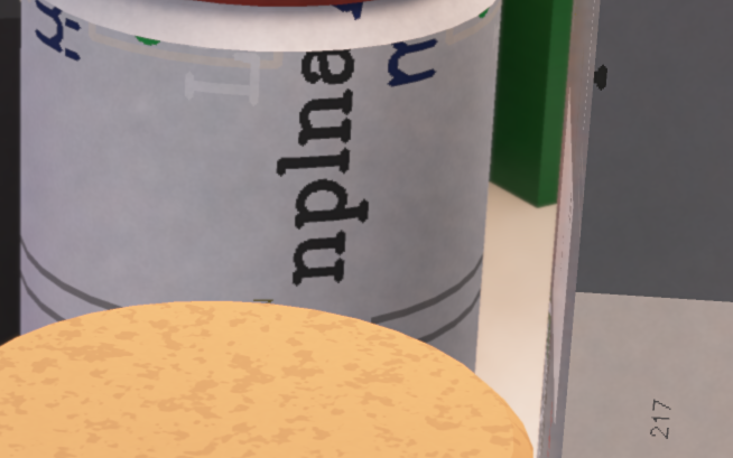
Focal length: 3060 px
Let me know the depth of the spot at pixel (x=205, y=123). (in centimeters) around 44.1 cm
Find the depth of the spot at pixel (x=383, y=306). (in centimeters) around 45.9 cm
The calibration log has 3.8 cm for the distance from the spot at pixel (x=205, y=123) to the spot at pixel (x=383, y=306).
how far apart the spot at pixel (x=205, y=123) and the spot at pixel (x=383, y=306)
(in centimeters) 3.8 cm
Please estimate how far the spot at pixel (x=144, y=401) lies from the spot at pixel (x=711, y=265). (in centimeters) around 10.4 cm
